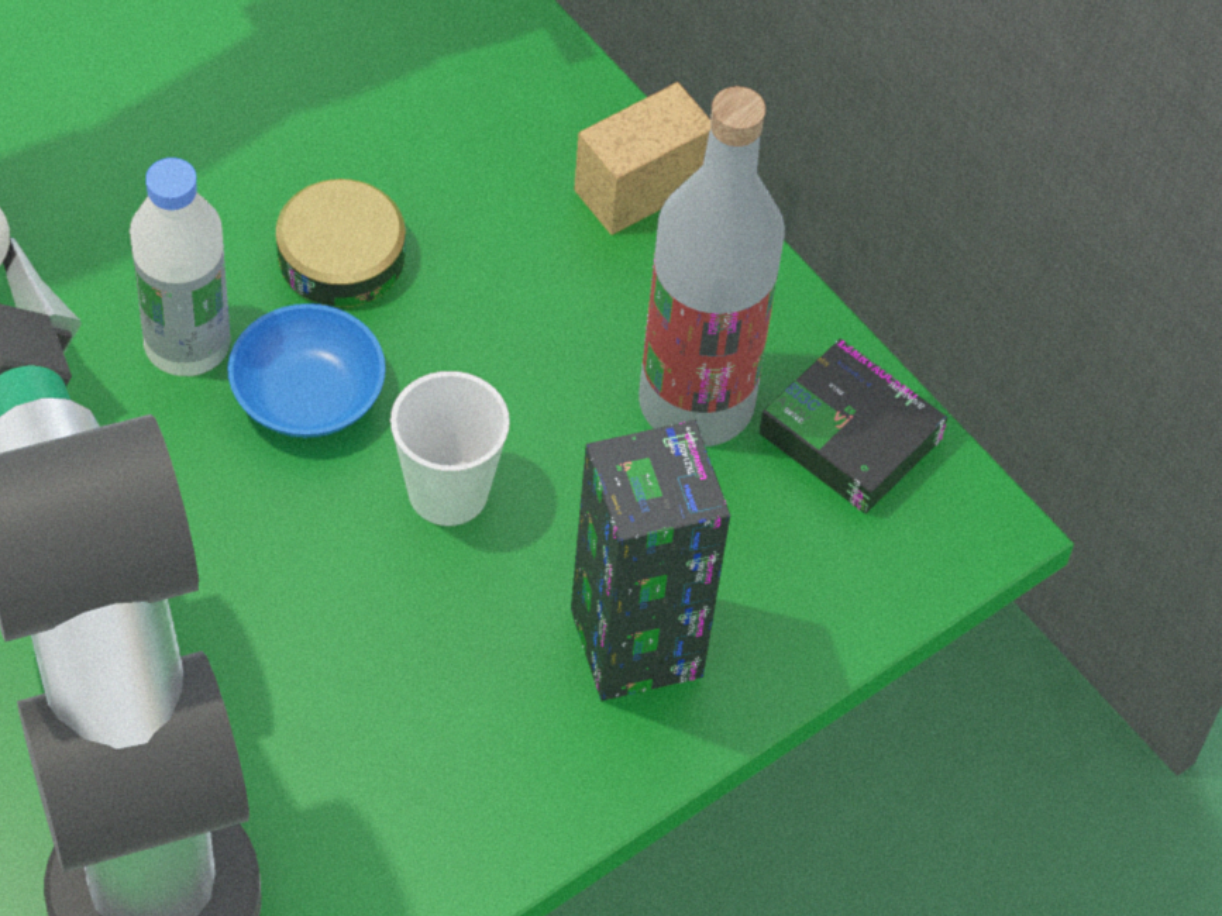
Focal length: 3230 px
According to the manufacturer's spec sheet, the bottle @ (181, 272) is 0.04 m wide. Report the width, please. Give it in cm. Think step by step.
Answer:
Real span = 4.0 cm (given)
So the width is 4.0 cm.
